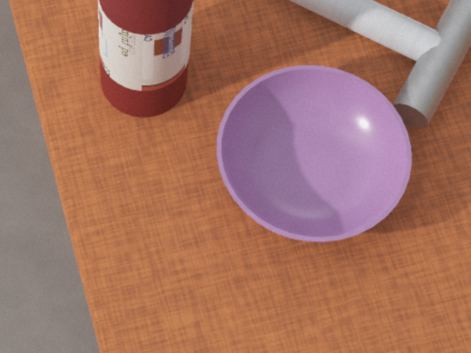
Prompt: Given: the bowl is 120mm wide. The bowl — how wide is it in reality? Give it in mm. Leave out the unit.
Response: 120

